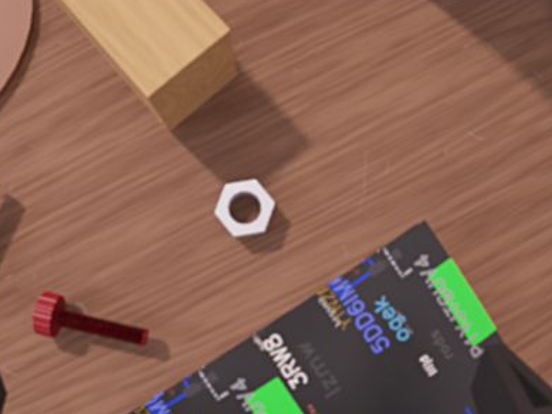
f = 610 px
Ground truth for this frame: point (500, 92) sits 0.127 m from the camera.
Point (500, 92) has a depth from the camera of 0.127 m.
